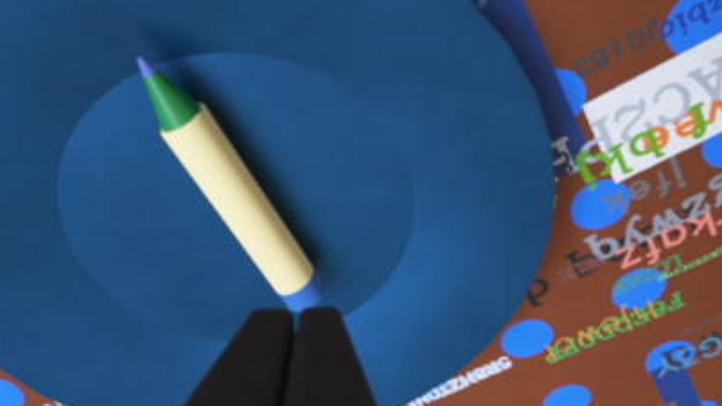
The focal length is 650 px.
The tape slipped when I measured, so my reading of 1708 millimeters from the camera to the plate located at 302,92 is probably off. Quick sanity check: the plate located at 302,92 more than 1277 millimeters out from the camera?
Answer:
Nope
